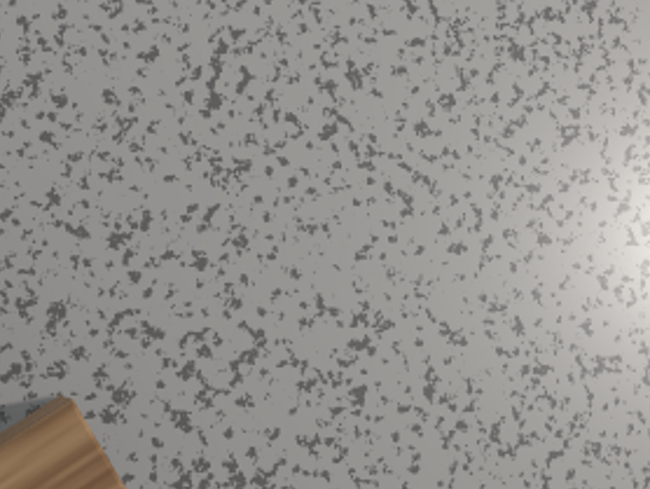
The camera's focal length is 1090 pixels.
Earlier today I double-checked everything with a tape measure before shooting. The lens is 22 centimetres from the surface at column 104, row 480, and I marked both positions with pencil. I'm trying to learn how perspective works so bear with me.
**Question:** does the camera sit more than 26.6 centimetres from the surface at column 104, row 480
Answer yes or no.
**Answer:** no

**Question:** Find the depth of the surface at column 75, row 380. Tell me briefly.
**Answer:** Depth: 24.6 centimetres.

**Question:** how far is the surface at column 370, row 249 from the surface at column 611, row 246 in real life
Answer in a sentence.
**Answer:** I get 6.6 centimetres.

